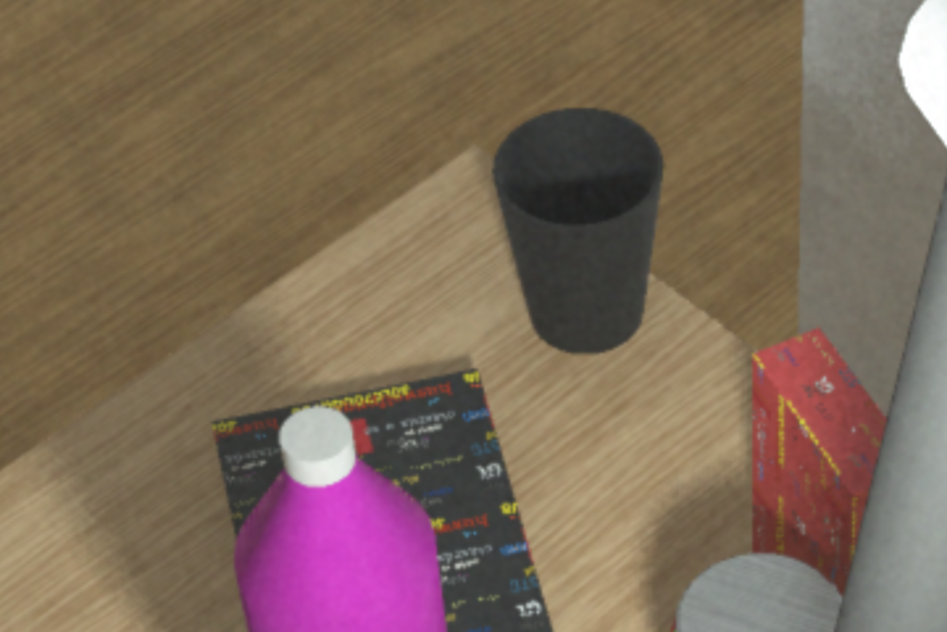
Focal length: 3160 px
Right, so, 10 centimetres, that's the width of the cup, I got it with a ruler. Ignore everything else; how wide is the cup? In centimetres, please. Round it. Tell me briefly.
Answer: I'll go with the given 10 centimetres.
